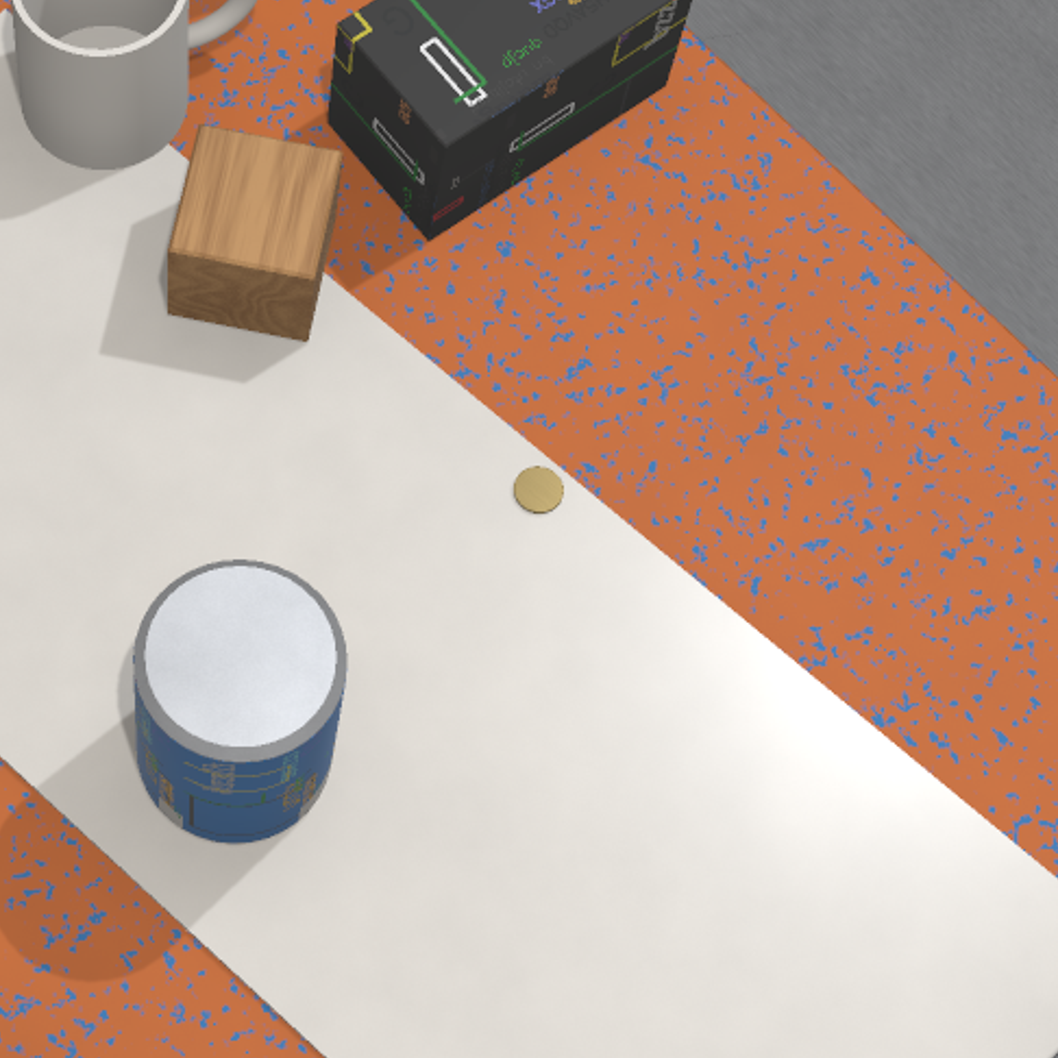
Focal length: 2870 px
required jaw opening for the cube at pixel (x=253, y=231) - 6 centimeters
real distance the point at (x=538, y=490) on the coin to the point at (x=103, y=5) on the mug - 27.4 centimeters
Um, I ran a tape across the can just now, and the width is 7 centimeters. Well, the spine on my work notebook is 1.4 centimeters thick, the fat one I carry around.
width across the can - 7 centimeters
